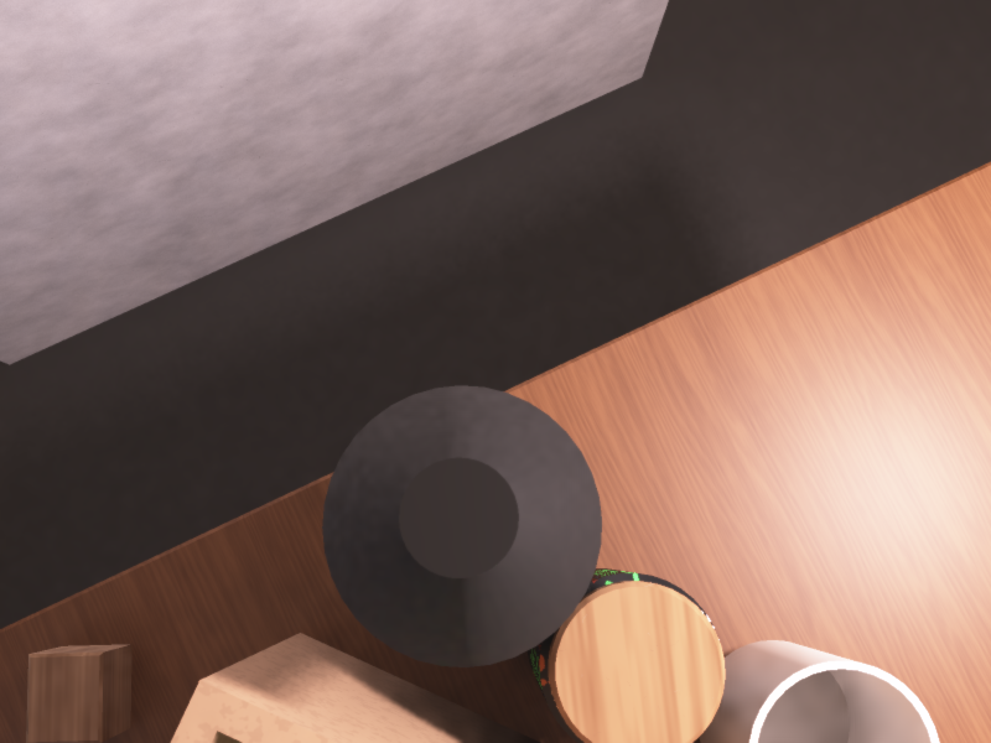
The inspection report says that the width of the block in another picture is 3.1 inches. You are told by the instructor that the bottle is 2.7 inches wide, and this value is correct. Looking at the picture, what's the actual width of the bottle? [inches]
2.7 inches
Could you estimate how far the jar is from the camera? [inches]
14.2 inches
